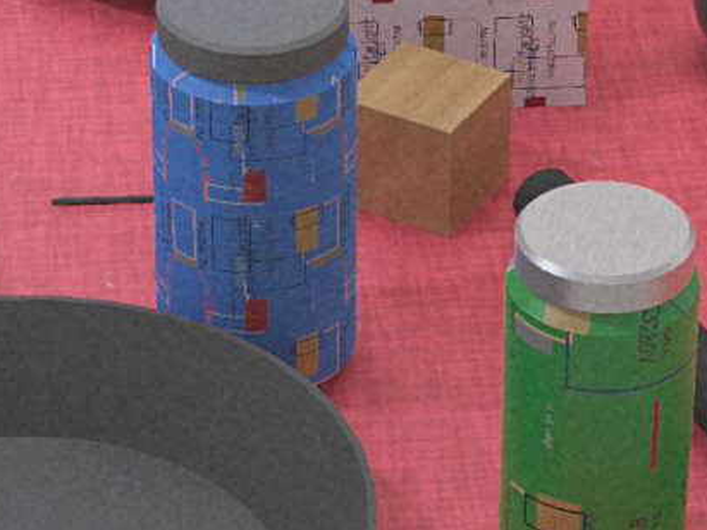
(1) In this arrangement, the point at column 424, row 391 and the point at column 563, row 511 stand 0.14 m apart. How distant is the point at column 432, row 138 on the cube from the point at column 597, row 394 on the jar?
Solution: A straight line from the point at column 597, row 394 on the jar to the point at column 432, row 138 on the cube would be 0.24 m long.
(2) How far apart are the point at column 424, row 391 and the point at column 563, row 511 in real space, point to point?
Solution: From the point at column 424, row 391 to the point at column 563, row 511 it is 0.14 m.
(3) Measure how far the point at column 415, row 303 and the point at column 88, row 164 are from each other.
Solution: The point at column 415, row 303 and the point at column 88, row 164 are 0.15 m apart.
